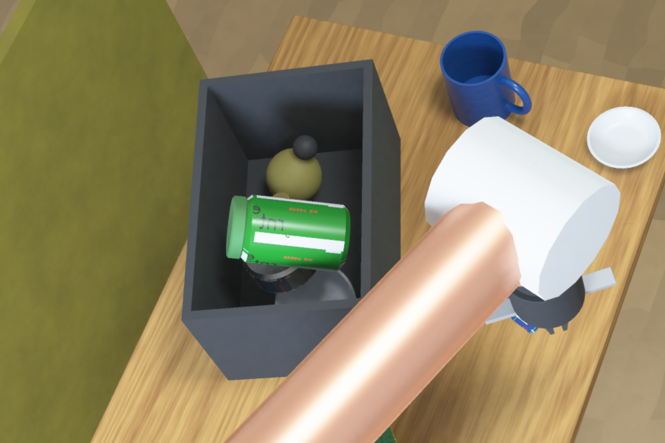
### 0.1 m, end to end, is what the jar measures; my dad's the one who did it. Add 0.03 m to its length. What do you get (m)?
0.13 m

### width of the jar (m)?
Approx. 0.06 m

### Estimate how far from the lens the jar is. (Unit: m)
Approx. 1.14 m

